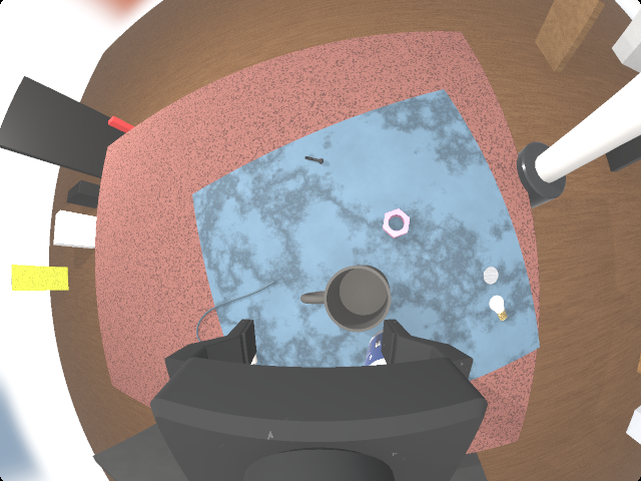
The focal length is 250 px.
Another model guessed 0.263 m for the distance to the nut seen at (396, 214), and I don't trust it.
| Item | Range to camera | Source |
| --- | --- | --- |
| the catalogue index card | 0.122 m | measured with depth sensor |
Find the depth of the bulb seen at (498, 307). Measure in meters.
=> About 0.252 m from the camera.
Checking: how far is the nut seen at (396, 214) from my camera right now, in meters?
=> It's 0.304 m away.
